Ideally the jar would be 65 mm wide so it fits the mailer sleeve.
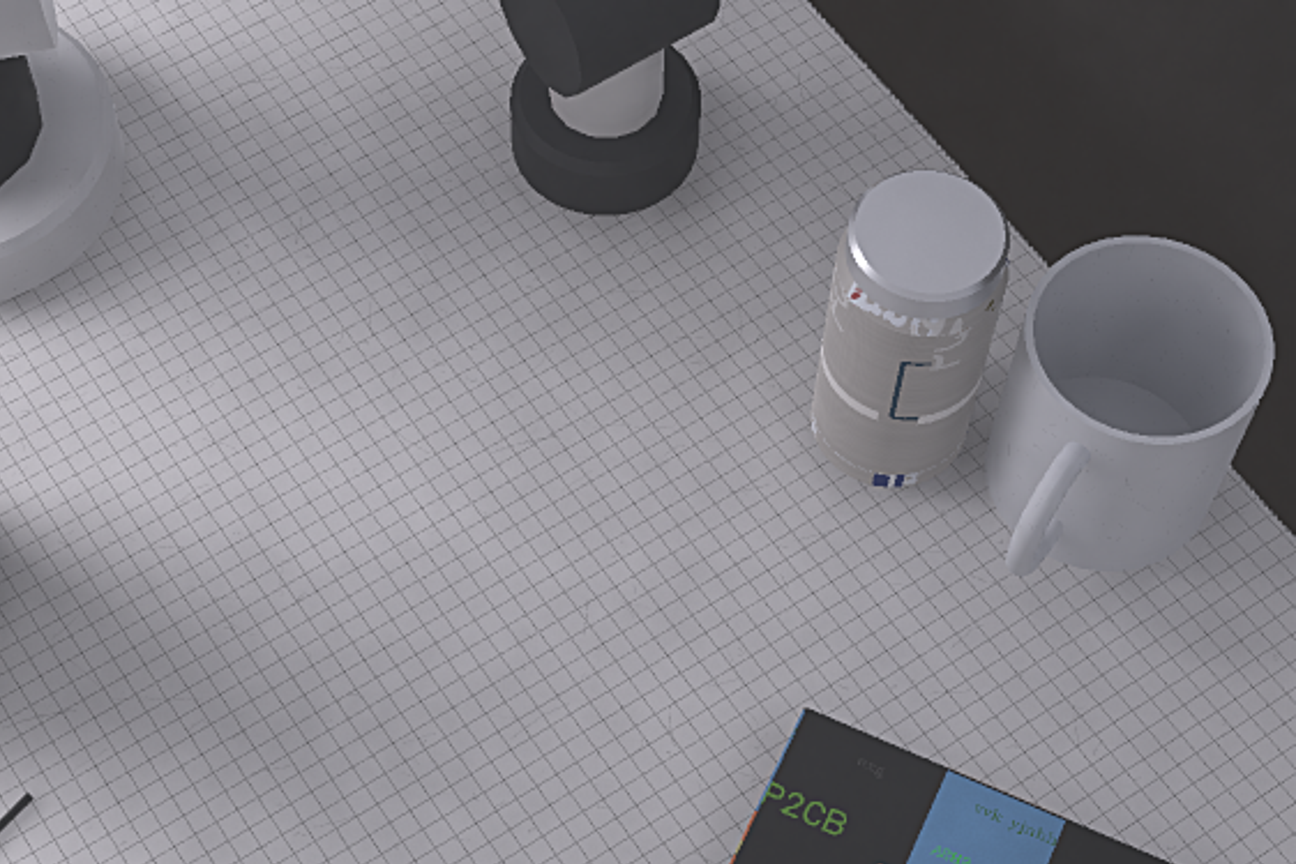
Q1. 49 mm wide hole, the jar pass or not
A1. nope

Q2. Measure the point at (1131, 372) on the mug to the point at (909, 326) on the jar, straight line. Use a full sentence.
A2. The segment joining the point at (1131, 372) on the mug and the point at (909, 326) on the jar has a length of 152 mm.

